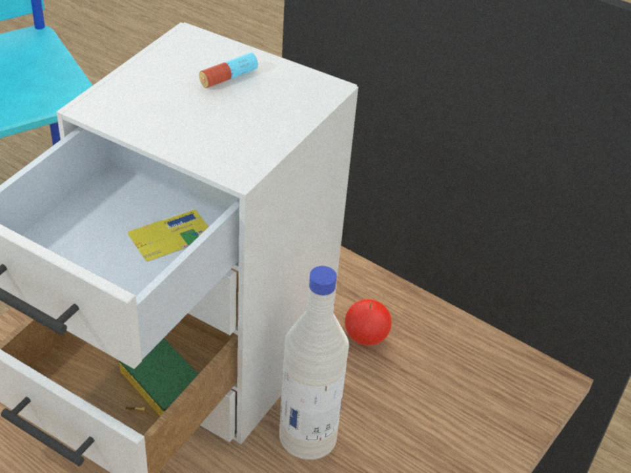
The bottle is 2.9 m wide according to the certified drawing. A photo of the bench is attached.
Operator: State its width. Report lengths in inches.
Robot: 2.9 m can't be right. It looks like about 2.9 in.
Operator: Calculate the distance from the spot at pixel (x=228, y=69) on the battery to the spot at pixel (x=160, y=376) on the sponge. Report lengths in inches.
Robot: 14.8 in.
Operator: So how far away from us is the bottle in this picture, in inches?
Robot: 44.8 in.
